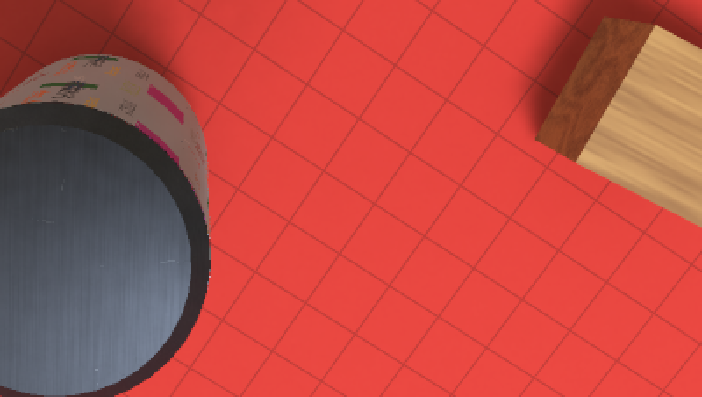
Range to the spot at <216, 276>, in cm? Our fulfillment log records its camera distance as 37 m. Roughly 37 cm. The 37 m figure must have the wrong number or unit.
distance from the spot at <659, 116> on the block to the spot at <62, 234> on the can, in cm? About 17 cm.
